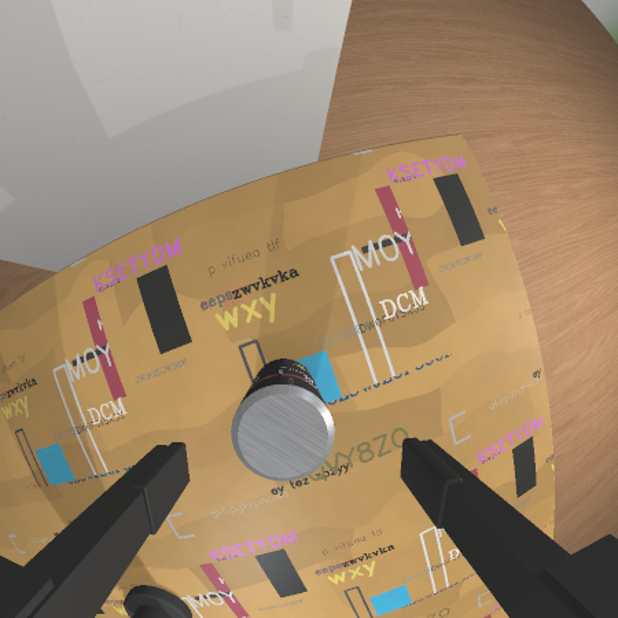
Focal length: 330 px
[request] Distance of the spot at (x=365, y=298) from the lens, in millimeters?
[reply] 293
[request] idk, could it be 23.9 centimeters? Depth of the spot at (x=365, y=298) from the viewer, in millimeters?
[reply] 293
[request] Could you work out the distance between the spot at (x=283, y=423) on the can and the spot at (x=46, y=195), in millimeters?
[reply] 748
